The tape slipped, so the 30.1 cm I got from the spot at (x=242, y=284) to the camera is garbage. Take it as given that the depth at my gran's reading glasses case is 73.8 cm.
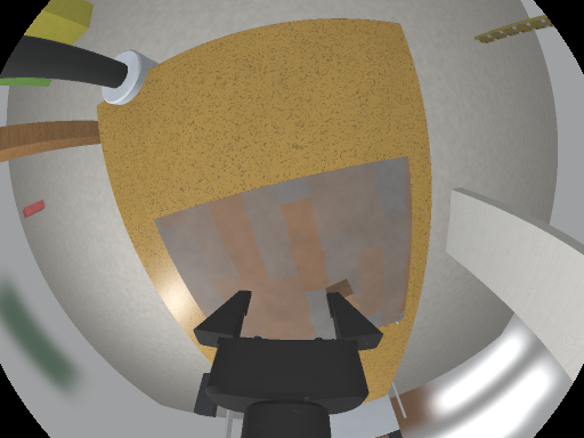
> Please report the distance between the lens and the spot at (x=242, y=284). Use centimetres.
Roughly 31.2 cm.
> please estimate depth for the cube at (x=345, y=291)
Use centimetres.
Maybe 29.1 cm.
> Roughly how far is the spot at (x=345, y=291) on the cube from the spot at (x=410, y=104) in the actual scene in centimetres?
That's roughly 29.7 cm.
